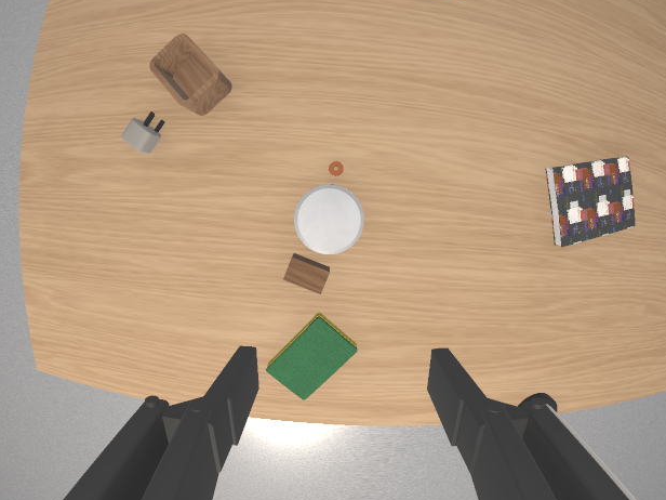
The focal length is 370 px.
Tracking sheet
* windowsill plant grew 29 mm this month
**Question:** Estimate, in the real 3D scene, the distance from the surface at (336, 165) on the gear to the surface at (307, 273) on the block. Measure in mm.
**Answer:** 145 mm

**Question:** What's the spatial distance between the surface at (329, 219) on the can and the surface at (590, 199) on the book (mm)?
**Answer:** 417 mm

